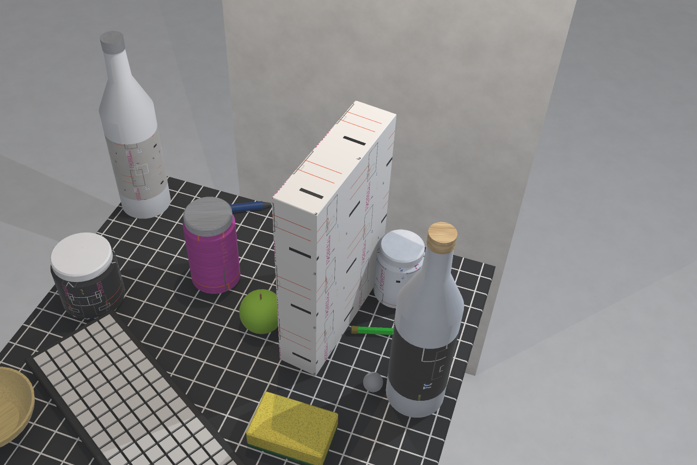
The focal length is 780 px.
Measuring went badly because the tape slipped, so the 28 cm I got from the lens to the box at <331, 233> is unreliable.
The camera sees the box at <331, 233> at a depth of 87.9 cm.
